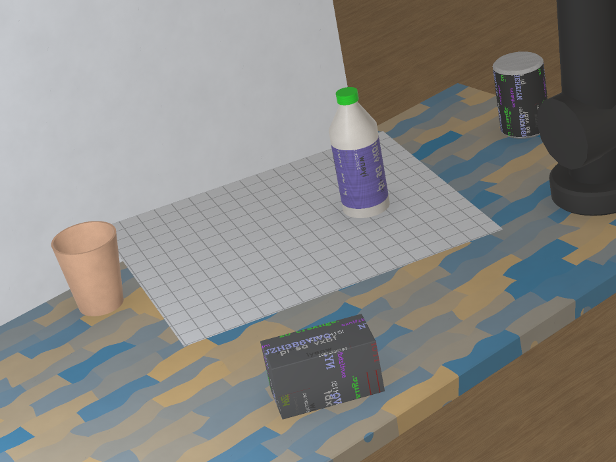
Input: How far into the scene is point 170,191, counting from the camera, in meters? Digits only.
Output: 2.78
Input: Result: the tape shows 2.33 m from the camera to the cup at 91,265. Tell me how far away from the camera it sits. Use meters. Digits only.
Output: 2.33
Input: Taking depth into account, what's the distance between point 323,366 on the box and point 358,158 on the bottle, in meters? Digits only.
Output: 0.47
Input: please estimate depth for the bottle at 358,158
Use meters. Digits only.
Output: 2.45
